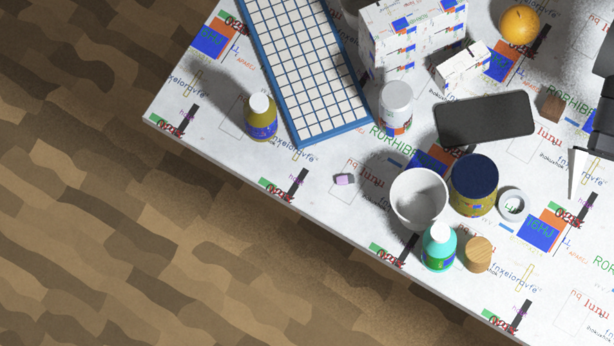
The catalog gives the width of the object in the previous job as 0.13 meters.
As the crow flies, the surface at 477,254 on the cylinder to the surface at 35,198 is 1.29 meters.
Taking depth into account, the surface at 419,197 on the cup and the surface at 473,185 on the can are 0.13 meters apart.
